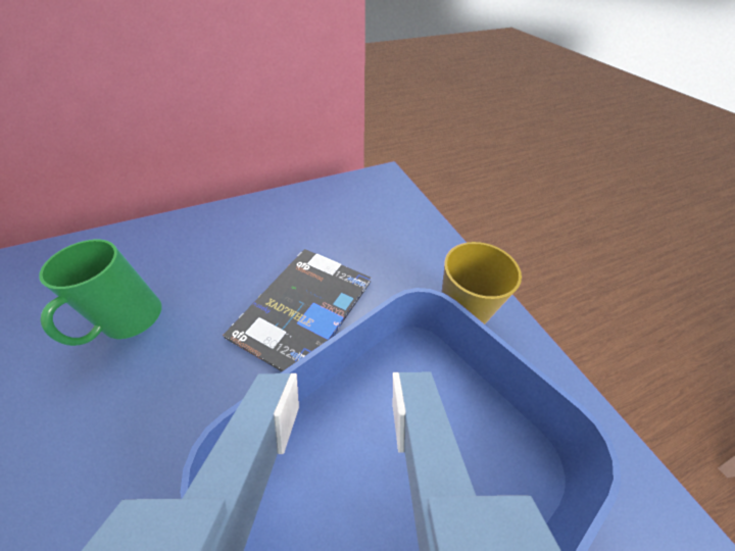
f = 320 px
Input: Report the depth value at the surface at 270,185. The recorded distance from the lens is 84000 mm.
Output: That 84000 mm doesn't fit this picture. I'd estimate 864 mm.
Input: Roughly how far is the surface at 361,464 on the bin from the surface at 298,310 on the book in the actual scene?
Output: 208 mm
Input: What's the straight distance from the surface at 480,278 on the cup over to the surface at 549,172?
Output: 2374 mm
